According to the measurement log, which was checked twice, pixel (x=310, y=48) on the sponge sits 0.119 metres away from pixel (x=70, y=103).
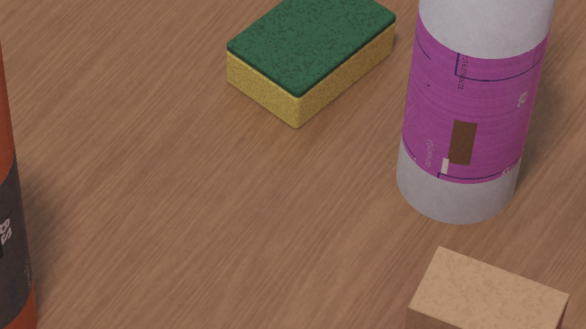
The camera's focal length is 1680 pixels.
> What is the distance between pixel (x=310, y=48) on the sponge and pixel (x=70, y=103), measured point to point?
It's 0.119 metres, as stated.
